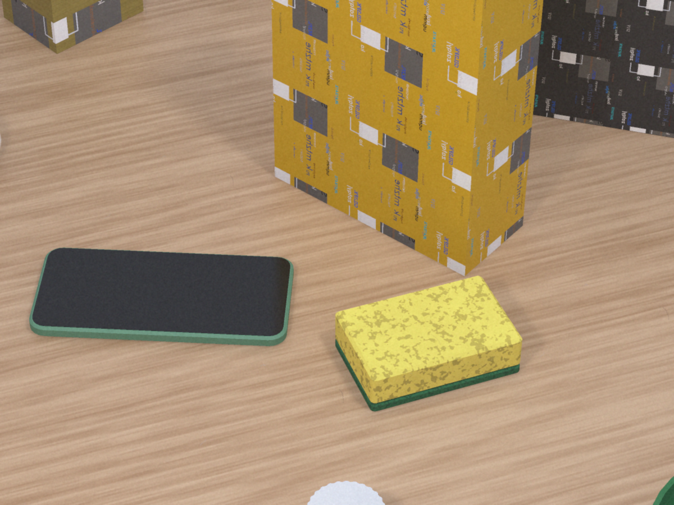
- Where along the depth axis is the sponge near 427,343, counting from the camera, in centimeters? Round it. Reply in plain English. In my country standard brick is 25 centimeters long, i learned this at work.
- Roughly 114 centimeters.
